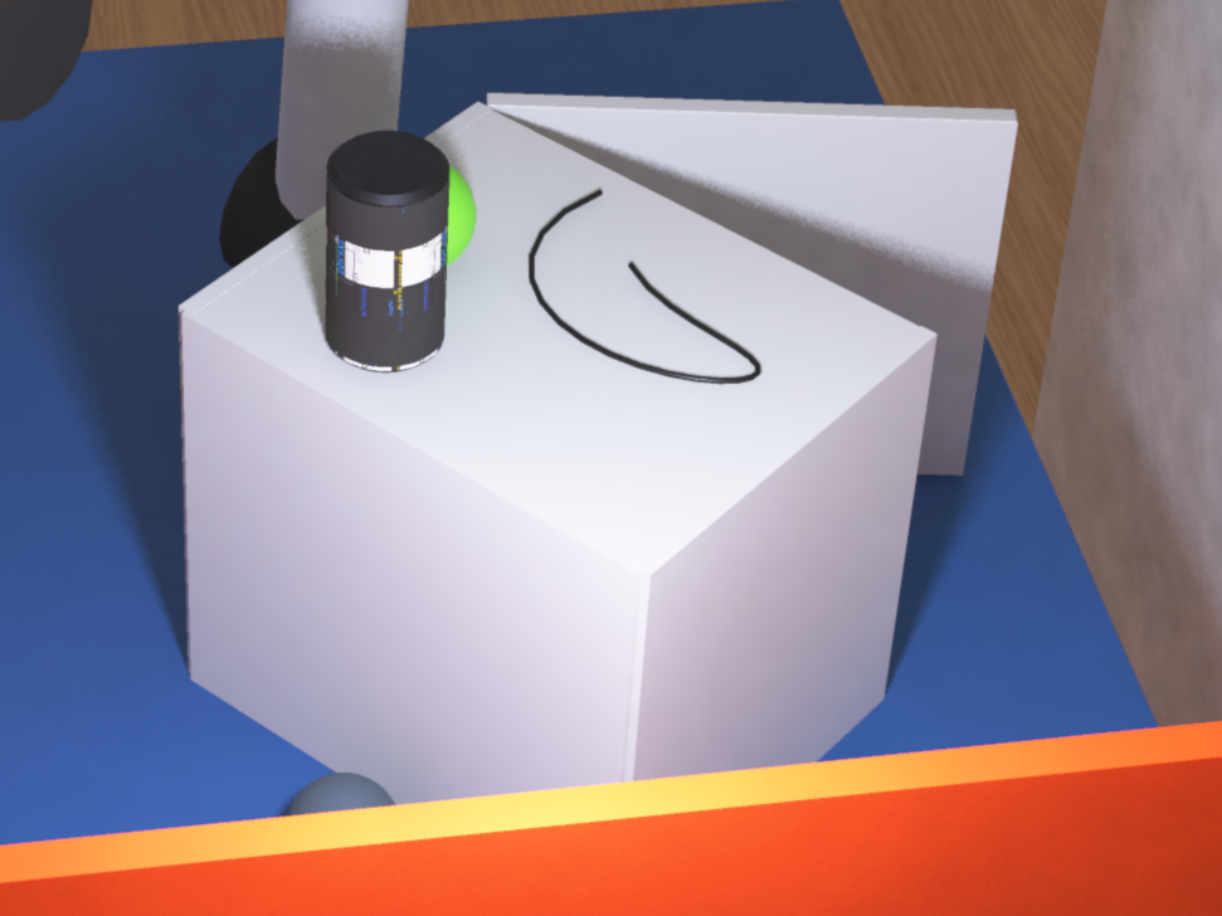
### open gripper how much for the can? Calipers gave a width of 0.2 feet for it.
0.2 feet

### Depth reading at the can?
6 feet

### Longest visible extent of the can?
0.4 feet

